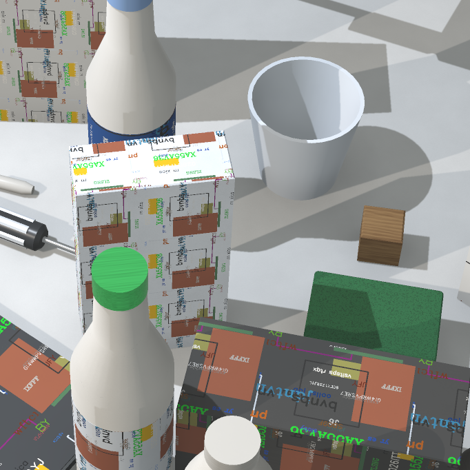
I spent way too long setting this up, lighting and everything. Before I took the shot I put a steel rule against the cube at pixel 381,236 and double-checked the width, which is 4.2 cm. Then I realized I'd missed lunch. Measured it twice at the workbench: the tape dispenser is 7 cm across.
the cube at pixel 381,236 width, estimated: 4.2 cm
